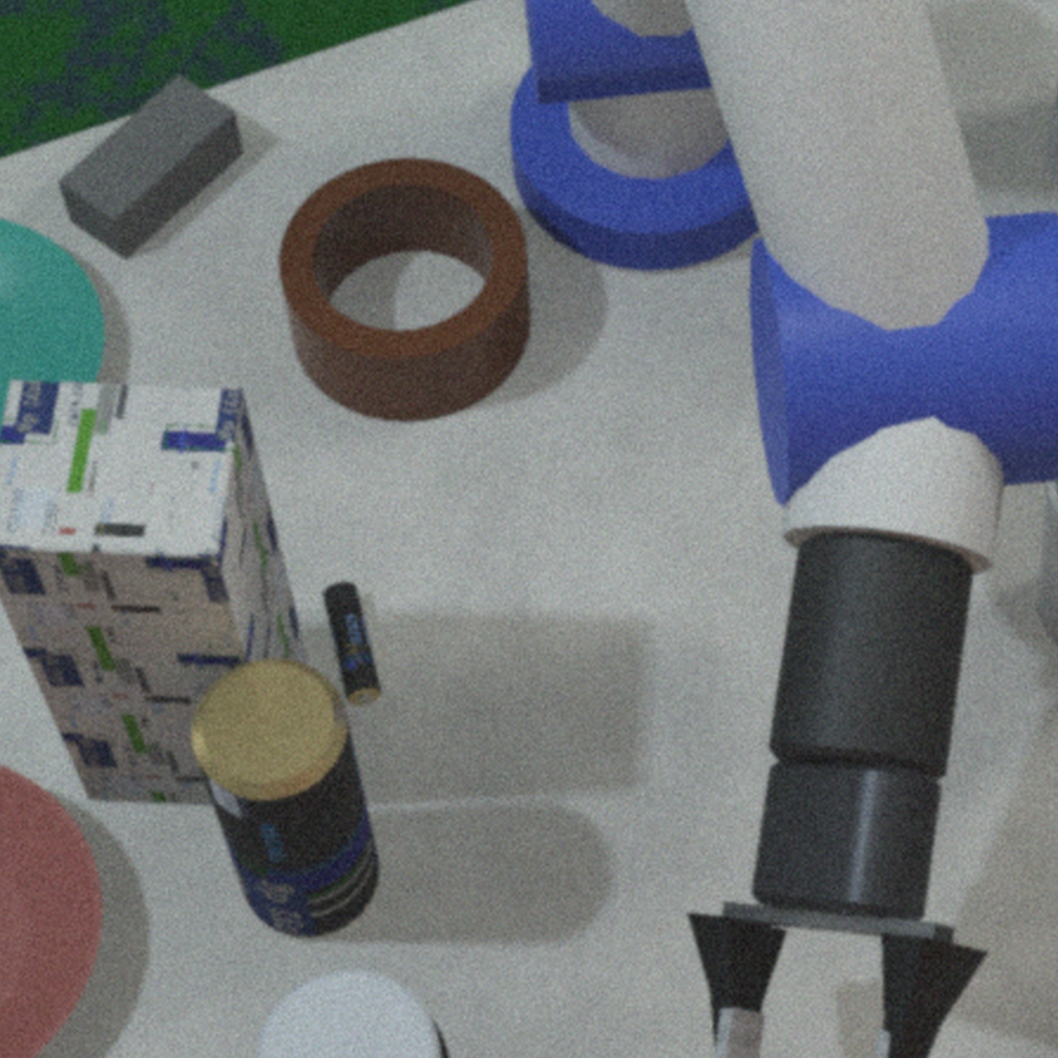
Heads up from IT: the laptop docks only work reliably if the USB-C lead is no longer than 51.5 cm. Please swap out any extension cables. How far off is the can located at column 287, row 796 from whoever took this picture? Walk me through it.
Physical span ≈ 5.1 cm
Opposite edges: (218, 816), (360, 780)
Span in pixels = √((360 - 218)² + (816 - 780)²) = 146 px
Focal length ≈ 2580 px
Depth = focal length · physical span / span in pixels = 2580 · 5.1 / 146 = 90.1 cm
